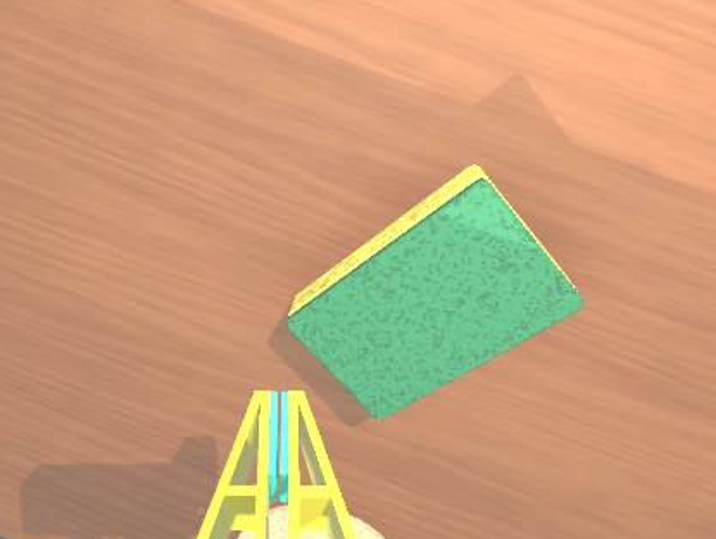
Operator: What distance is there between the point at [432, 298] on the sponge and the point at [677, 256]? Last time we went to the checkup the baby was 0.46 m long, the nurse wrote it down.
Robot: Looks like 0.1 m.
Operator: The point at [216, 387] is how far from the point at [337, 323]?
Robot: Straight line: 0.09 m.
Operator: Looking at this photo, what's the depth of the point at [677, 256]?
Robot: Estimated at 0.23 m.
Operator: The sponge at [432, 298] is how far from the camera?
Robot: About 0.22 m.
